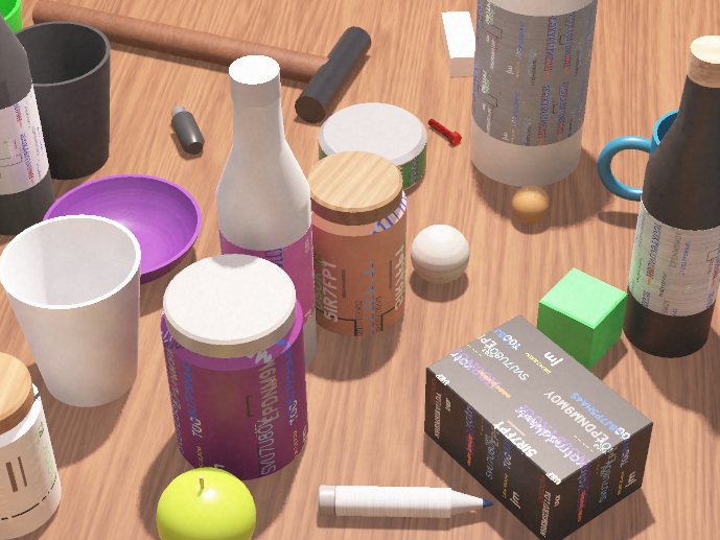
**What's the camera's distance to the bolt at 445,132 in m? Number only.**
1.198

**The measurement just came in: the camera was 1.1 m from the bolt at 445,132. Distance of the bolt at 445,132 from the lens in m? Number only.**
1.1

